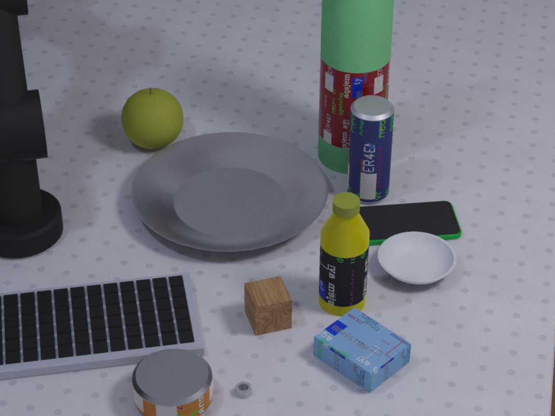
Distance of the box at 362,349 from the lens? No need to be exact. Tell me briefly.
The depth of the box at 362,349 is 1.5 metres.
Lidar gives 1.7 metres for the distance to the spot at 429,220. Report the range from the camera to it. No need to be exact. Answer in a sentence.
The spot at 429,220 has a depth from the camera of 1.7 metres.
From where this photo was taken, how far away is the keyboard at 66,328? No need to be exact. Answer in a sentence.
Along the camera's viewing axis, the keyboard at 66,328 is 1.5 metres out.
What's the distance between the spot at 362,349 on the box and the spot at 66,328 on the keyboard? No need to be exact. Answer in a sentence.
Measured in 3D, the distance from the spot at 362,349 on the box to the spot at 66,328 on the keyboard is 0.3 metres.
